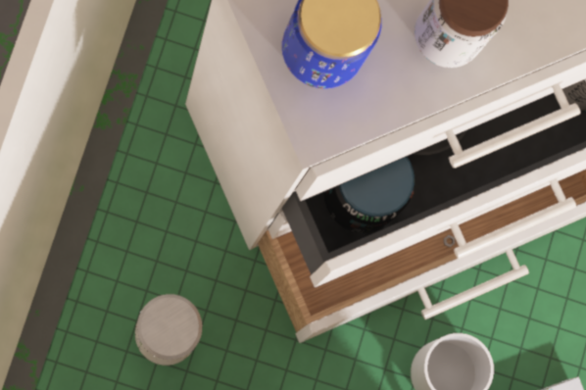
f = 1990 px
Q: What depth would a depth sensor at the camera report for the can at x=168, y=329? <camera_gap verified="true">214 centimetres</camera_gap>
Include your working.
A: Distance: about 214.0 cm, as given
There's nothing to calculate: the depth is 214.0 cm.
